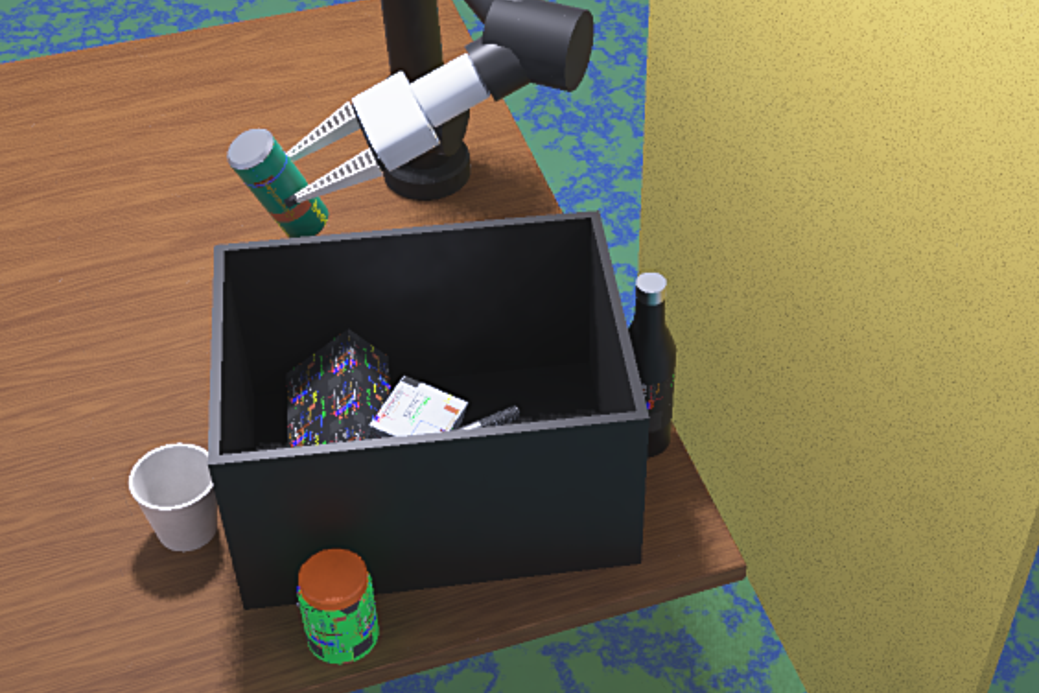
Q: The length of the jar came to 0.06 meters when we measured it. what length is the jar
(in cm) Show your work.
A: Real span ≈ 6.0 cm, as given
No estimate is needed, so the answer is 6.0 cm.
